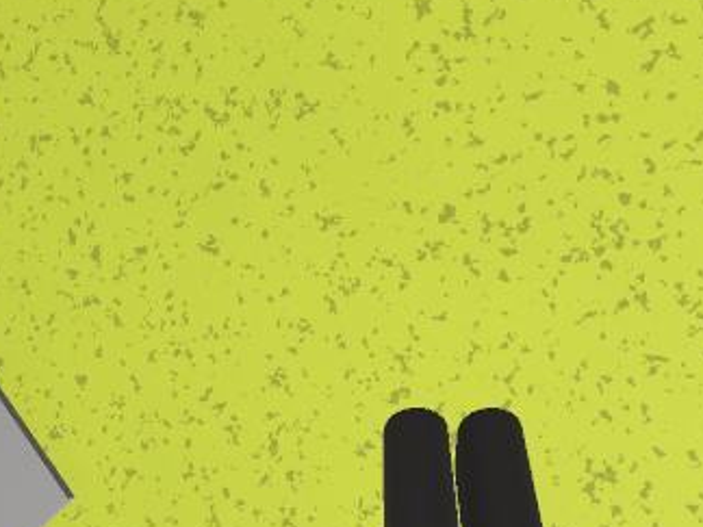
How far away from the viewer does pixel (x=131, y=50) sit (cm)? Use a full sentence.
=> Pixel (x=131, y=50) has a depth from the camera of 16.7 cm.
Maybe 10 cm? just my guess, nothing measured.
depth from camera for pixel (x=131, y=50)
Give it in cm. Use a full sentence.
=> The scene depth at pixel (x=131, y=50) is 16.7 cm.
